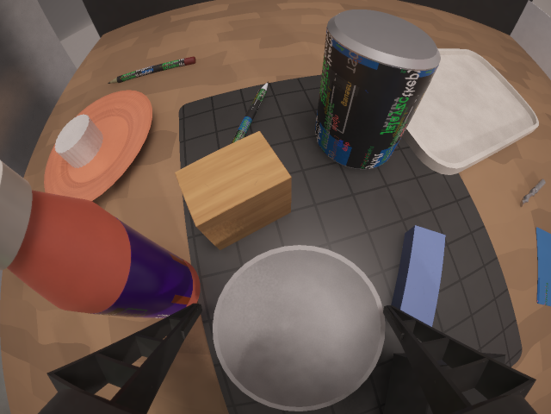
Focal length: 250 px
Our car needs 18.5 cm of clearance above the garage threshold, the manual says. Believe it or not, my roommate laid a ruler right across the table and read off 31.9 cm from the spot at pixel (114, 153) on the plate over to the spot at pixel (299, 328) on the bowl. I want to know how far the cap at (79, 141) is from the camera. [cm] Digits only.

26.4

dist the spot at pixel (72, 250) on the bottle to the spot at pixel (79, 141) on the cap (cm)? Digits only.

28

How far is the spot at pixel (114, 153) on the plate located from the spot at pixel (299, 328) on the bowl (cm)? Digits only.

31.9

